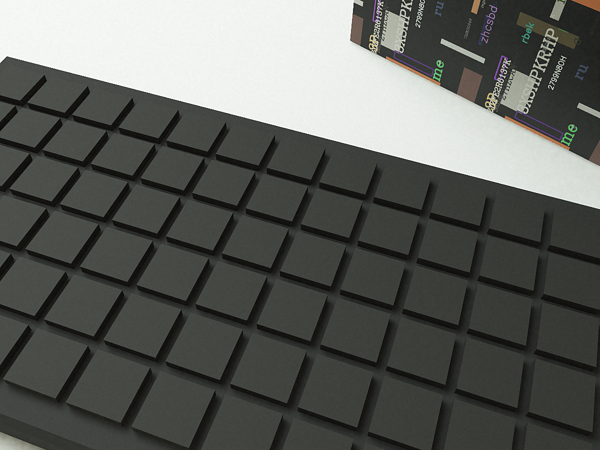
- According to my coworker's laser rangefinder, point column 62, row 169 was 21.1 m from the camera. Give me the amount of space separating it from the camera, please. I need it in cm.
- It looks closer to 21.1 centimeters, so I'd double-check that 21.1 m.
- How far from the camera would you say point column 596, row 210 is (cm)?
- approx. 20.8 centimeters
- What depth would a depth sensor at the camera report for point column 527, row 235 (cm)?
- approx. 19.7 centimeters
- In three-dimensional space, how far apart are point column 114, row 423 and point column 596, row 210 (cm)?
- approx. 16.4 centimeters
